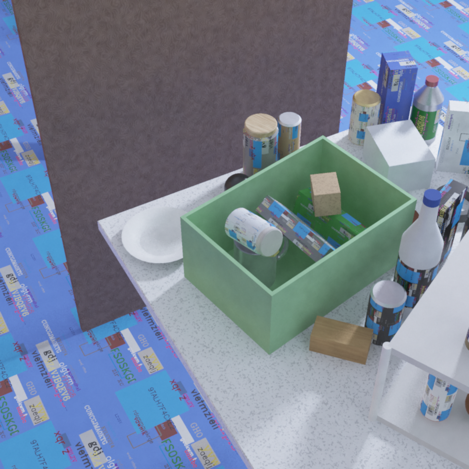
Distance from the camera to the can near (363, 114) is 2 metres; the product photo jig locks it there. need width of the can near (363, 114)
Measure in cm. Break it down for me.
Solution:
Distance from the camera = 200.0 cm (from the question)
Edge pixels: (350, 115), (378, 119)
Apparent span = √((378 − 350)² + (119 − 115)²) = 28 px
Focal length ≈ 840 px
True span = distance from the camera × apparent span / focal length = 200.0 × 28 / 840 = 6.7 cm
